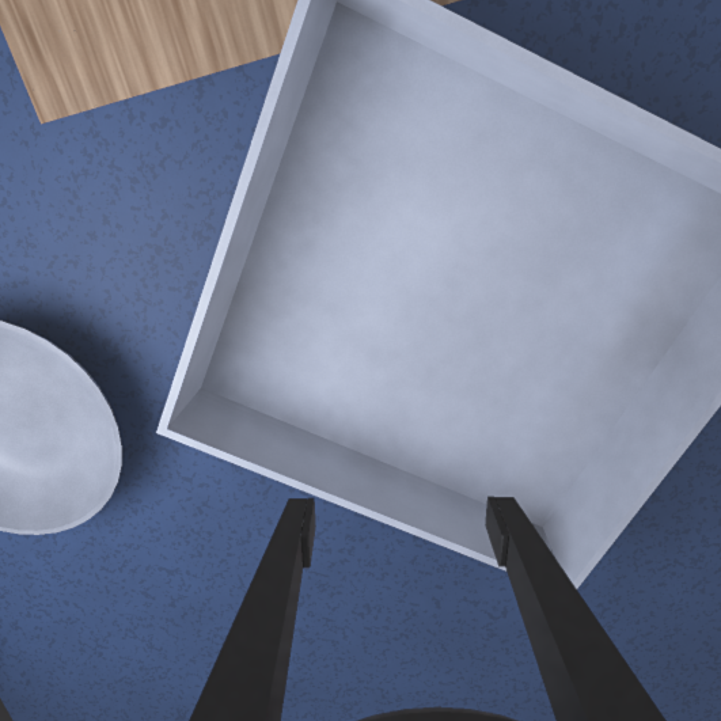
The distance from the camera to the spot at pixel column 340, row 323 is 28.3 centimetres.
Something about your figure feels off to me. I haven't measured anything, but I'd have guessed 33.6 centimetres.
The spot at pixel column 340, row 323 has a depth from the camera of 28.3 centimetres.
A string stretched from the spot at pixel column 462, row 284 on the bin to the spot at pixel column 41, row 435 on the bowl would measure 26.1 centimetres.
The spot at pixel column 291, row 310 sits 28.2 centimetres from the camera.
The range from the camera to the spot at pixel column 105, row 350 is 29.9 centimetres.
